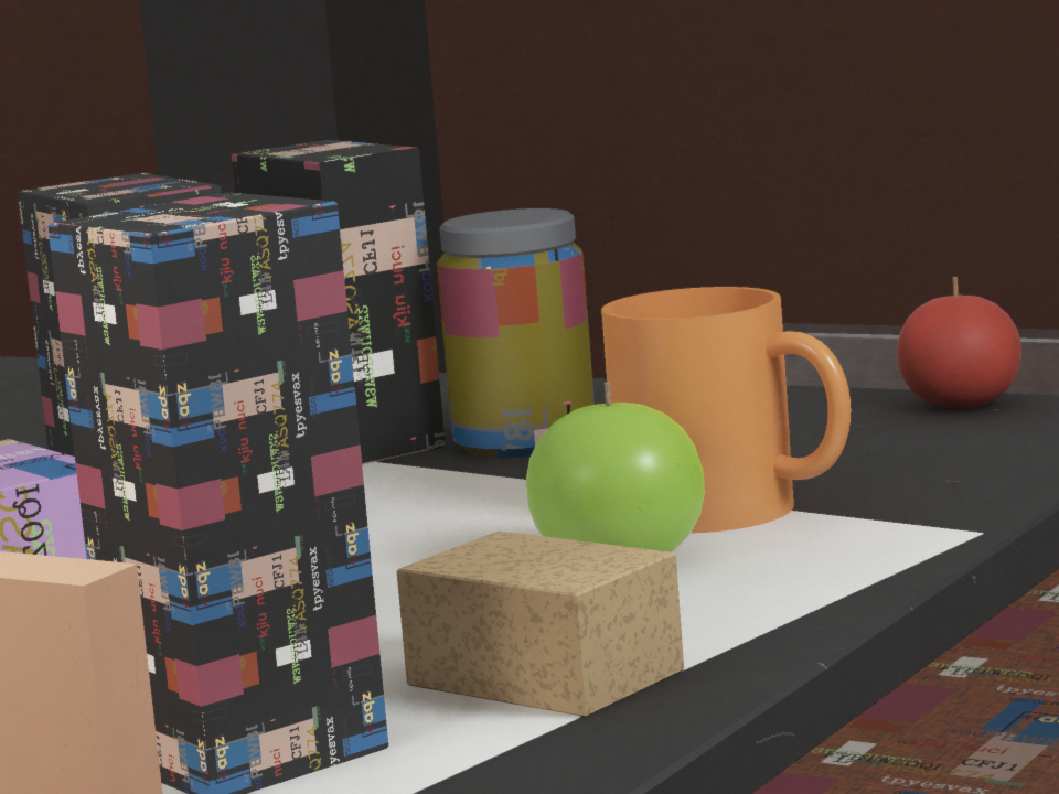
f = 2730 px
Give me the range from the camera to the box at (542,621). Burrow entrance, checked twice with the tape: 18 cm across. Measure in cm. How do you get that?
Real size ~ 10.6 cm
Opposite edges: (400, 606), (682, 641)
Size in the image = sqrt((682 - 400)**2 + (641 - 606)**2) = 284 px
Distance = focal length * real size / size in the image = 2730 * 10.6 / 284 = 101.9 cm
